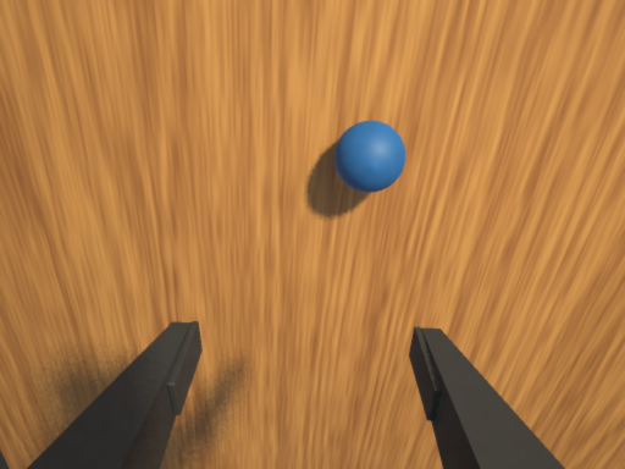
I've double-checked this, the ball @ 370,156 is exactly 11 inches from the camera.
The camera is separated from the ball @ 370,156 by 11 inches.
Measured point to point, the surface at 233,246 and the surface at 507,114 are 10.3 inches apart.
